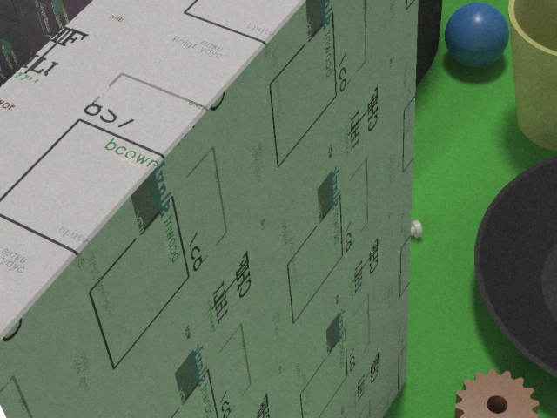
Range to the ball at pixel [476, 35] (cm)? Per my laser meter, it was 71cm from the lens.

71

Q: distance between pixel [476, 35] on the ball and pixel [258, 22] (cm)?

41

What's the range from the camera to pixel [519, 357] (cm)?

59.8

